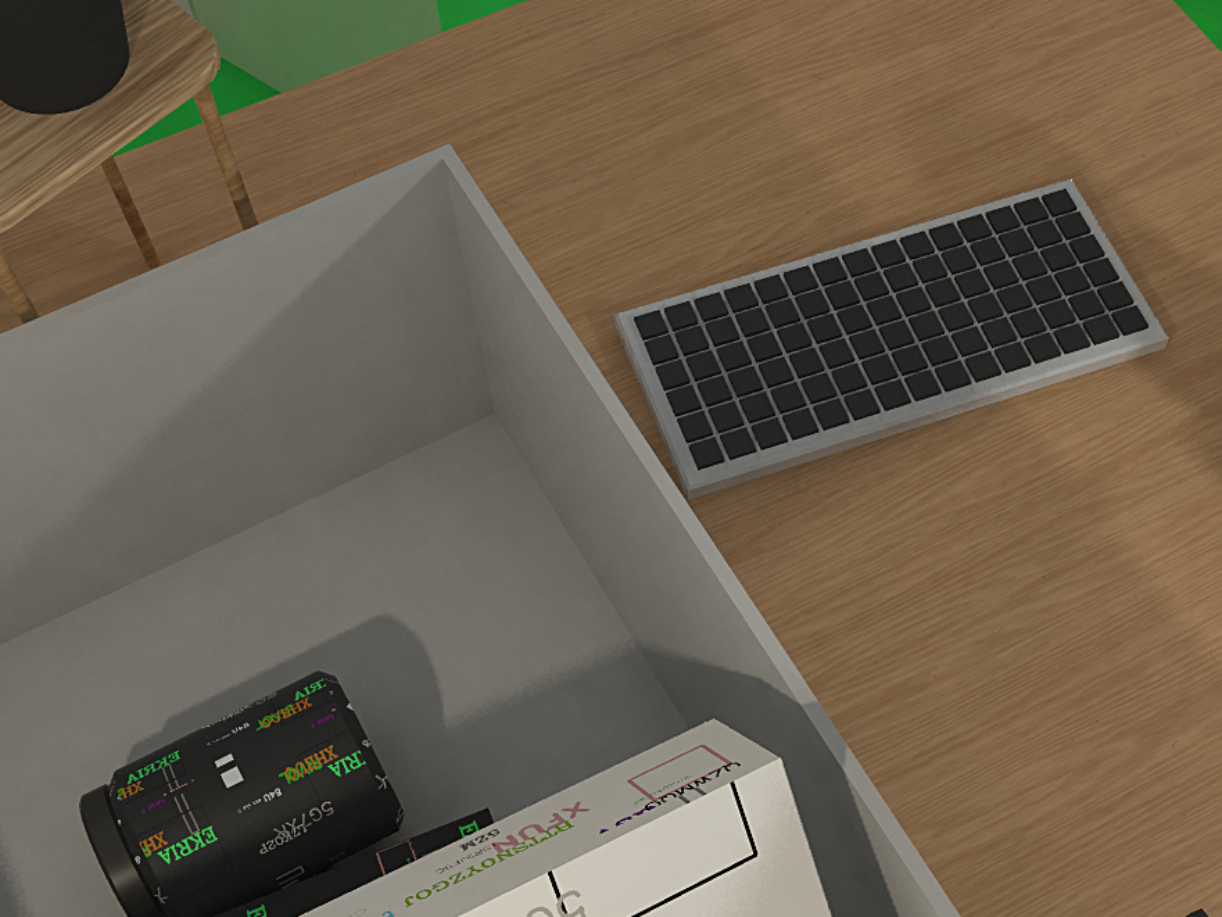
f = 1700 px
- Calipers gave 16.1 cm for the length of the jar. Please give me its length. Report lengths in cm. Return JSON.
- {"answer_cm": 16.1}
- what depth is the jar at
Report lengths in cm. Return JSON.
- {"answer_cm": 96.2}
